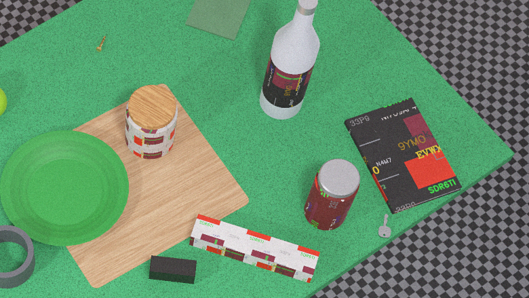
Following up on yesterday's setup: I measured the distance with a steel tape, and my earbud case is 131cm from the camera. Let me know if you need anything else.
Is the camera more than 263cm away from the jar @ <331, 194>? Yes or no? no
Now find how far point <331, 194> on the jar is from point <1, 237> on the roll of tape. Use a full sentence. Measured in 3D, the distance from point <1, 237> on the roll of tape to point <331, 194> on the jar is 55cm.
